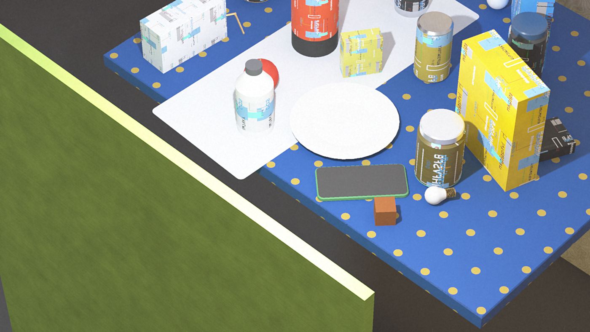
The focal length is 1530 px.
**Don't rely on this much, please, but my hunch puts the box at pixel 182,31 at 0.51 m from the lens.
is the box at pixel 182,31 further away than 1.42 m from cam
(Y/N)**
Y

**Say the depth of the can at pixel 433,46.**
2.74 m

